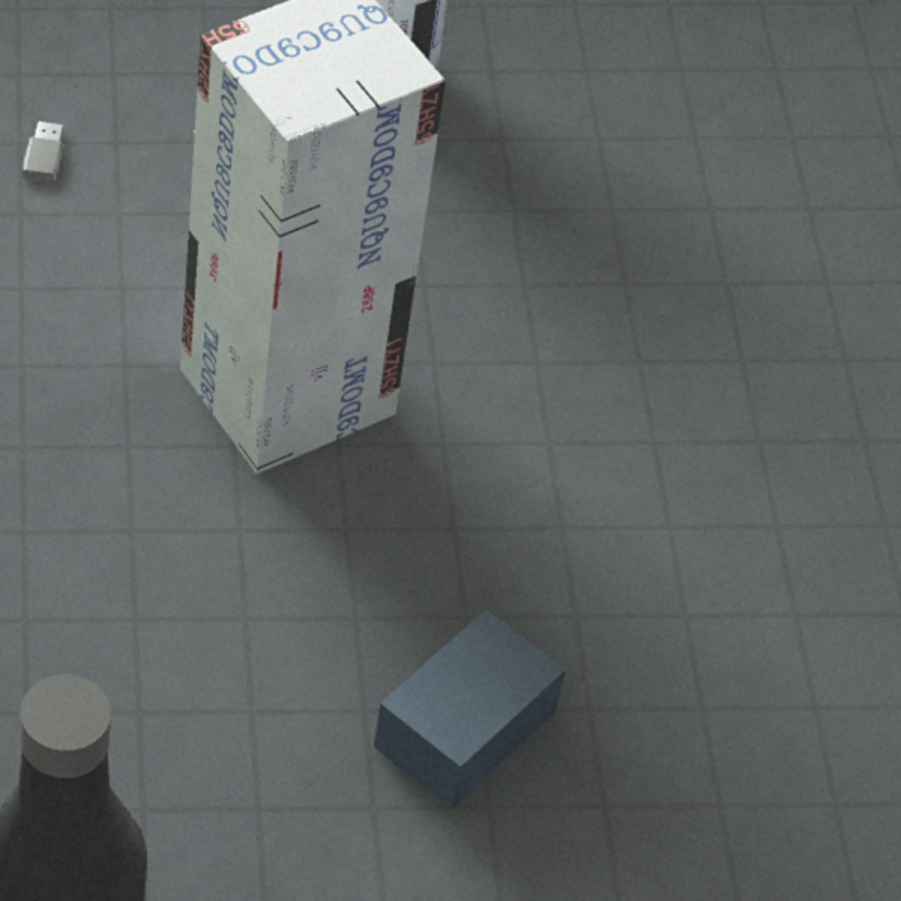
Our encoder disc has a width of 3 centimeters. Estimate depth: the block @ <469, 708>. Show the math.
Physical span ≈ 5.1 cm
Opposite edges: (426, 662), (511, 753)
Span in pixels = √((511 − 426)² + (753 − 662)²) = 125 px
Focal length ≈ 3030 px
Depth = focal length × physical span ÷ span in pixels = 3030 × 5.1 ÷ 125 = 123.6 cm
